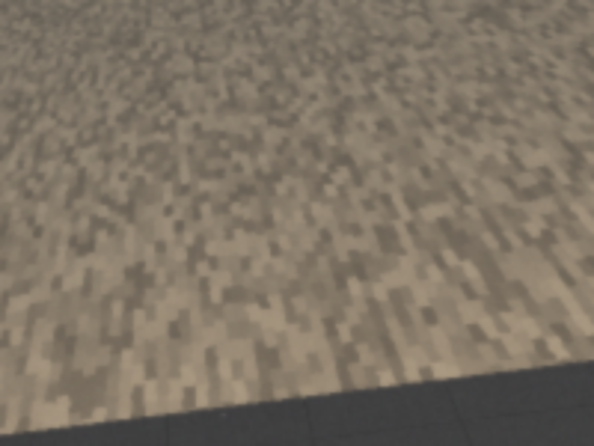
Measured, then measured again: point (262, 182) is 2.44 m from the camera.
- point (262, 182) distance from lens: 2.44 m
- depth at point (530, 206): 2.2 m
